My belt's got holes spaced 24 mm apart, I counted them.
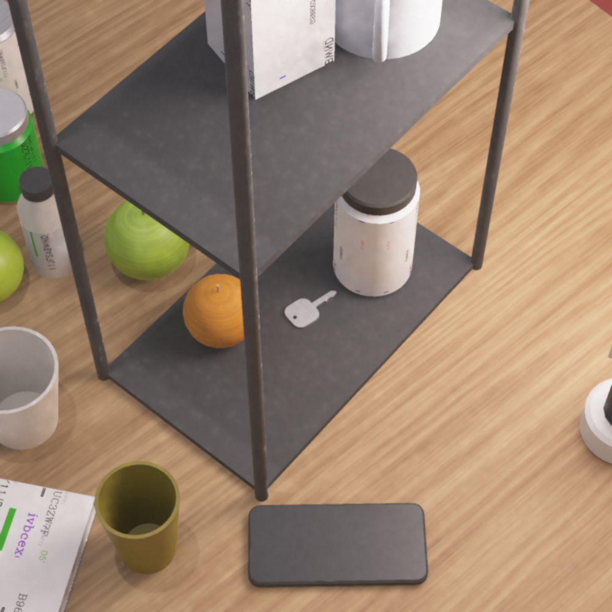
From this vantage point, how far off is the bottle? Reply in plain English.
Estimated at 1275 mm.

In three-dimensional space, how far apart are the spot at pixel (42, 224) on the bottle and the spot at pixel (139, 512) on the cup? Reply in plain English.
Roughly 276 mm in a straight line.

